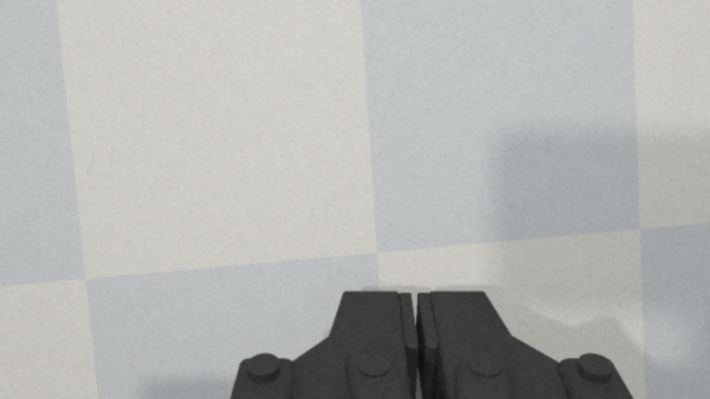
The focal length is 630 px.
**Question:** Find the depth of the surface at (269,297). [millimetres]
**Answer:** 113

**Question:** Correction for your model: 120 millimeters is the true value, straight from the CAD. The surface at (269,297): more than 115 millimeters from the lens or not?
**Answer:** Yes.

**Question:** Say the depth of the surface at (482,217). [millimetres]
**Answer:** 124

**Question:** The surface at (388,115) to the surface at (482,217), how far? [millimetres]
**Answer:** 27

